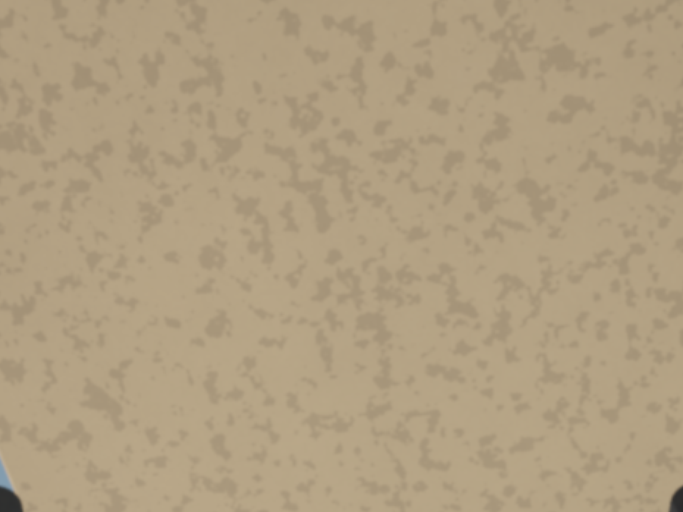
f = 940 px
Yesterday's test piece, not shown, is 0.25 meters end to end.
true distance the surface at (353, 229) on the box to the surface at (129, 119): 0.033 meters
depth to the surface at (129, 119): 0.121 meters
